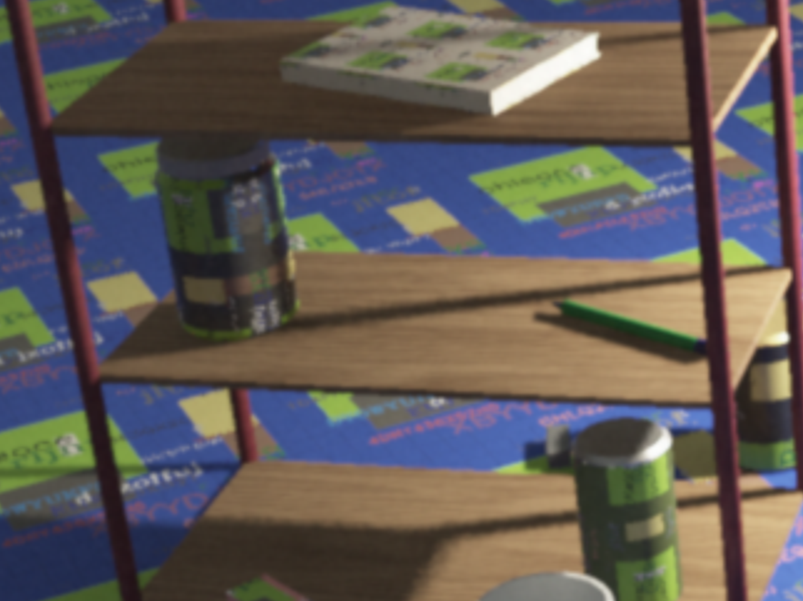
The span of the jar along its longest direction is 14 cm.
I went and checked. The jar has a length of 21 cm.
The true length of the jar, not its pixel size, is 21 cm.
